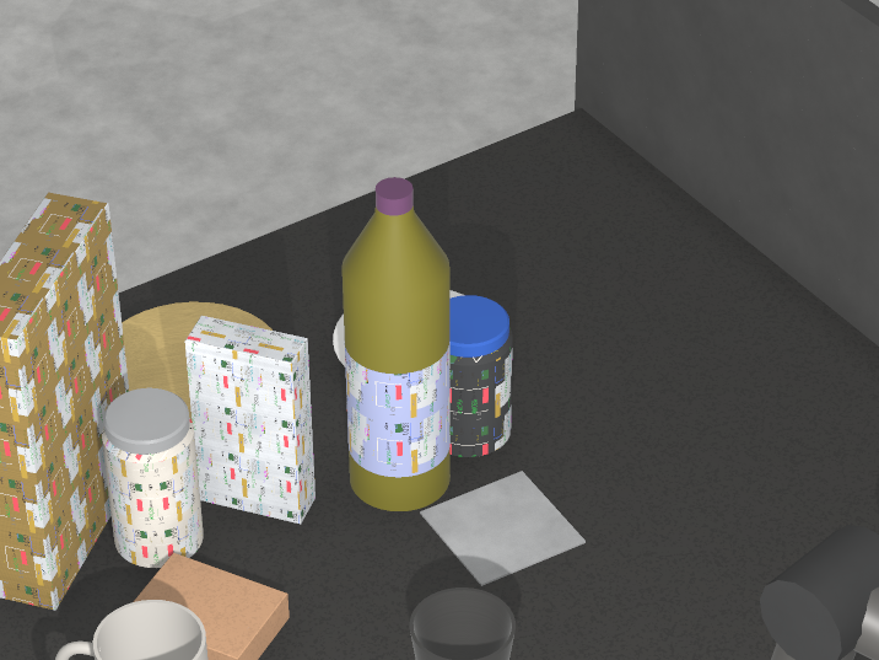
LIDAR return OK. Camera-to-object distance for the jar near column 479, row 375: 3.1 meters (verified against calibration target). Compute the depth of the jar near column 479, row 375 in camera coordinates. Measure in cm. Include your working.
Depth = 310.0 cm (your figure)
Answer: 310.0 cm
